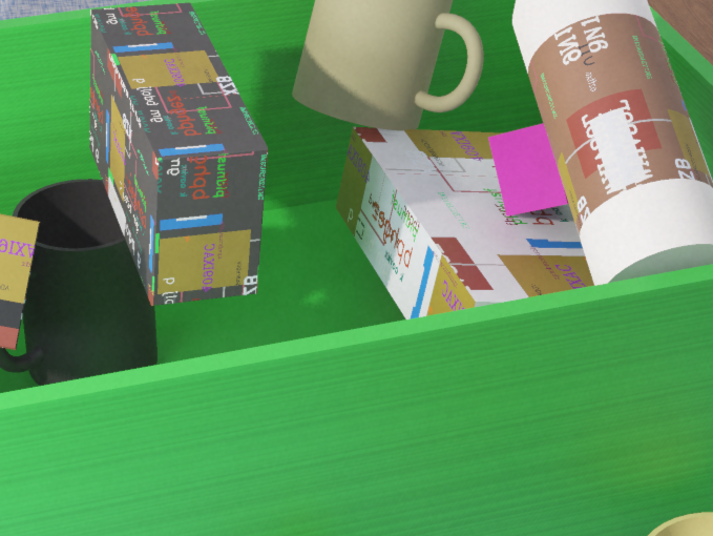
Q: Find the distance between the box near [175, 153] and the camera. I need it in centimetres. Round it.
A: approx. 97 centimeters
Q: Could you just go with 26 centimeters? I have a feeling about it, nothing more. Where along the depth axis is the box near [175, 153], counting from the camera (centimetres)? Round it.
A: approx. 97 centimeters
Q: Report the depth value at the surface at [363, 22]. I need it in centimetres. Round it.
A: approx. 114 centimeters
